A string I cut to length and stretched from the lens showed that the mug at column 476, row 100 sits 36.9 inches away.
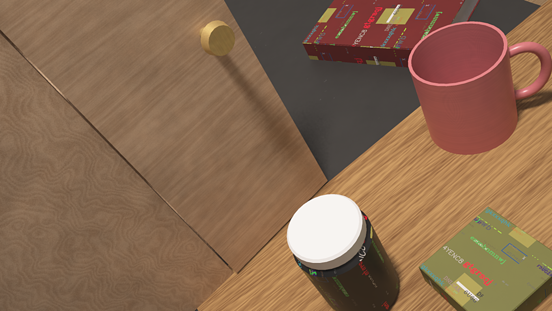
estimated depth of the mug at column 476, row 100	36.9 inches
